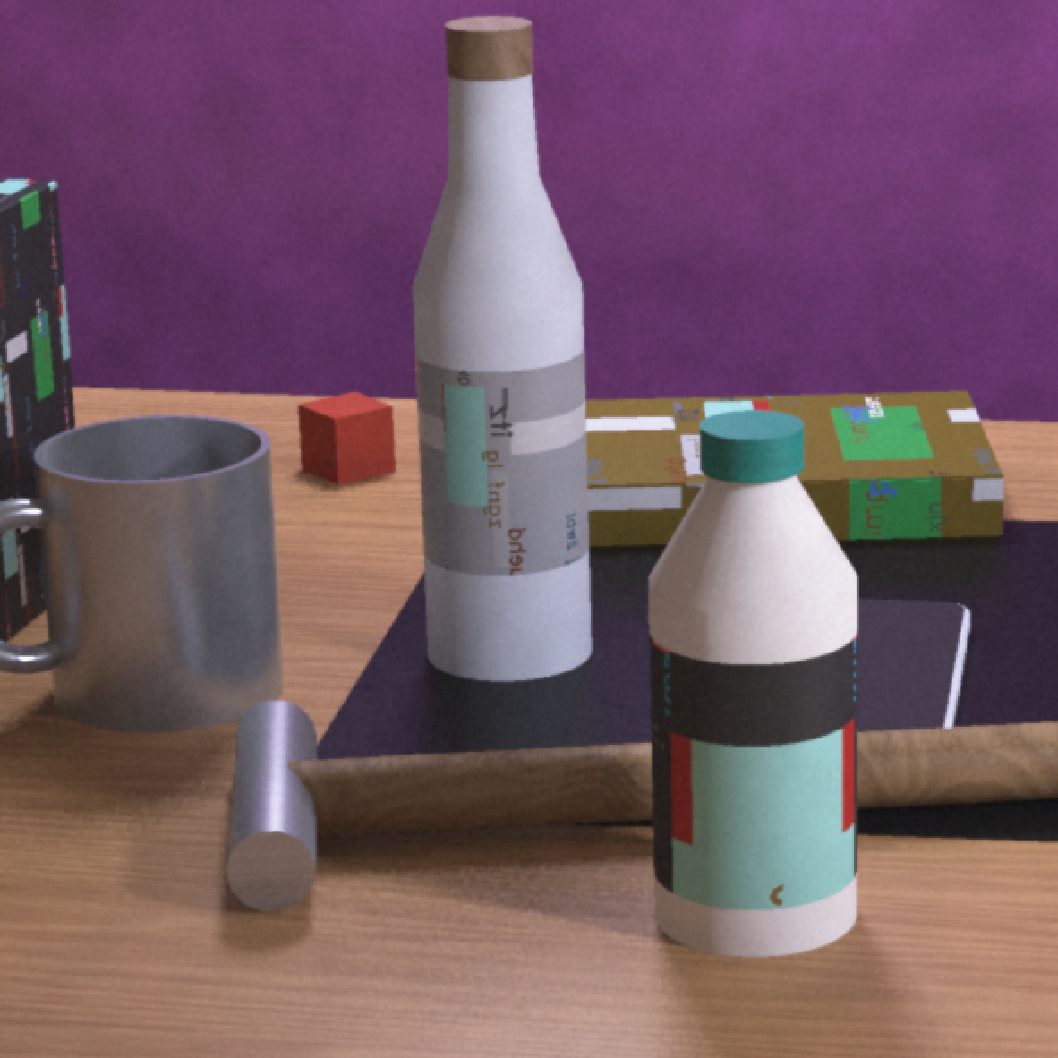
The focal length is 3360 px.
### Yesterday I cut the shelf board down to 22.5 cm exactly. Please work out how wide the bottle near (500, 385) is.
roughly 5.9 cm

